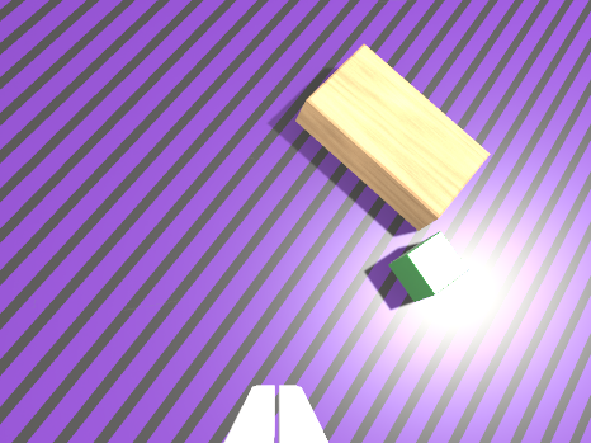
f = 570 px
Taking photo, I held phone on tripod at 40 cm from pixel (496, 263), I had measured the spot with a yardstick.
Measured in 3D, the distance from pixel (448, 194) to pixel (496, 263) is 6.9 cm.
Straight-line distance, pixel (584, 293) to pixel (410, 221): 13.6 cm.
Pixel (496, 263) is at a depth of 40 cm.
